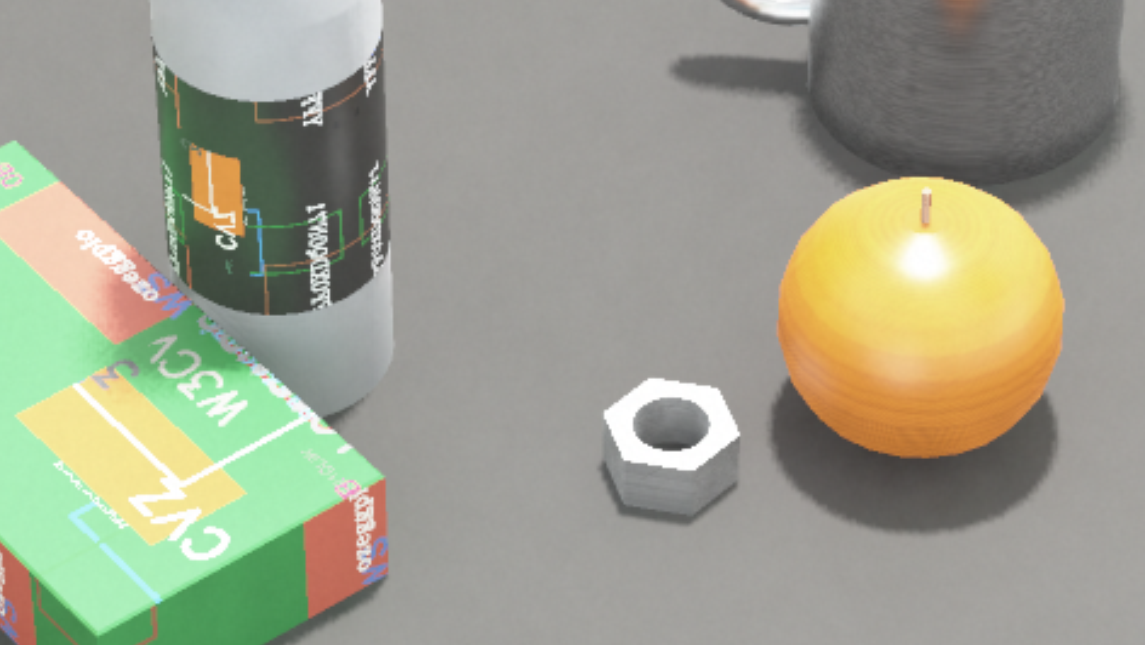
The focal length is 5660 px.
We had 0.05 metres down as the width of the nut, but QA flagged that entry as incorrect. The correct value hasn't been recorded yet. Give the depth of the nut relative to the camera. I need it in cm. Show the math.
Physical span ~ 3.5 cm
Edge pixels: (605, 447), (738, 447)
Span in the image = 738 - 605 = 133 px
Distance from the camera = focal length * physical span / span in the image = 5660 * 3.5 / 133 = 148.9 cm
